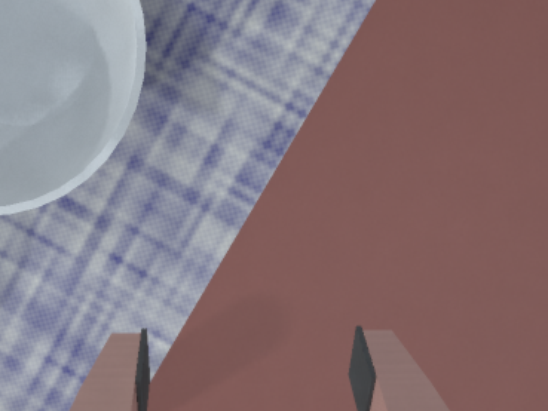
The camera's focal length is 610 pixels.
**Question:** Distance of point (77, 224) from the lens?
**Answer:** 24.3cm.

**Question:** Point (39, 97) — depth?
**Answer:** 22.7cm.

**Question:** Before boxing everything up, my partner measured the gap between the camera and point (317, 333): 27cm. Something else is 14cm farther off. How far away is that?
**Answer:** 41cm.

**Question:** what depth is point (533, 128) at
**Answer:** 24.9cm.

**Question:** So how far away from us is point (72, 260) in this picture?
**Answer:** 26.2cm.

